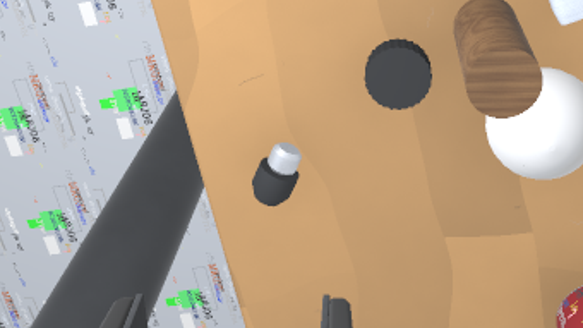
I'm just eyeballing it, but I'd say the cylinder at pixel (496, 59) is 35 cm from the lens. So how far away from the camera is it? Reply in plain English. In camera coordinates, the cylinder at pixel (496, 59) has a depth of 35.5 cm.
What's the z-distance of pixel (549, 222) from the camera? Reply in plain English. The depth of pixel (549, 222) is 47.9 cm.
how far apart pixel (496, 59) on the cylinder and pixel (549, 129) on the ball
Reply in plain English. A string stretched from pixel (496, 59) on the cylinder to pixel (549, 129) on the ball would measure 6 cm.
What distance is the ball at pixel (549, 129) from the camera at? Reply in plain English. In camera coordinates, the ball at pixel (549, 129) has a depth of 39.4 cm.
